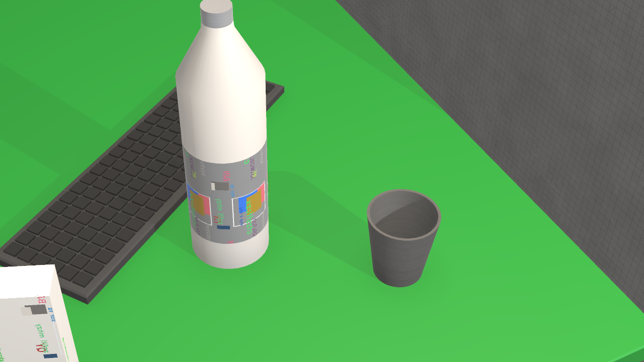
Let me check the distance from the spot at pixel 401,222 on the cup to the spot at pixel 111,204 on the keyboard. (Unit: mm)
339 mm
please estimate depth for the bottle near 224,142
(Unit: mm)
901 mm
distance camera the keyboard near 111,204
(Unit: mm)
1071 mm
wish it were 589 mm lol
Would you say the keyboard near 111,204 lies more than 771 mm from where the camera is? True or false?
true
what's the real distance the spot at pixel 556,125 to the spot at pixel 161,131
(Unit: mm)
516 mm
